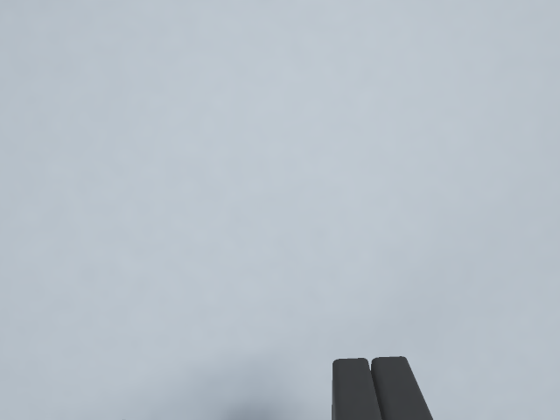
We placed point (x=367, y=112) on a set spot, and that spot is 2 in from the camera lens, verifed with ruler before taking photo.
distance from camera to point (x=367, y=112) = 2 in
